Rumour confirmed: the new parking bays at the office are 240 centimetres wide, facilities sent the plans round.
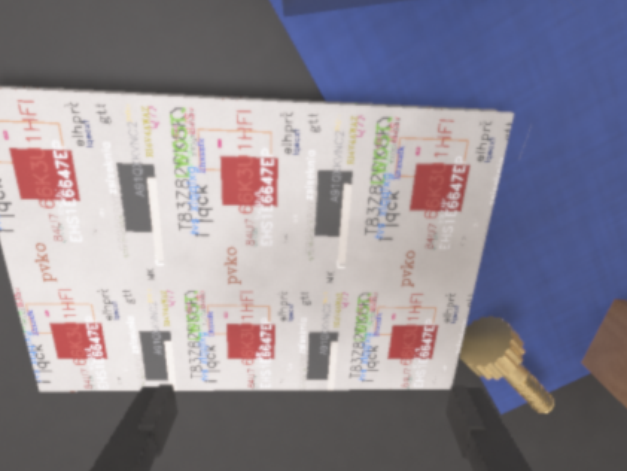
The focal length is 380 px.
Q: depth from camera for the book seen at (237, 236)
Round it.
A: 16 centimetres
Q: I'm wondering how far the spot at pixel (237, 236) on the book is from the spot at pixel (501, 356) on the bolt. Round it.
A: 13 centimetres
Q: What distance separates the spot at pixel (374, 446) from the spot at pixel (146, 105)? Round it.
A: 23 centimetres
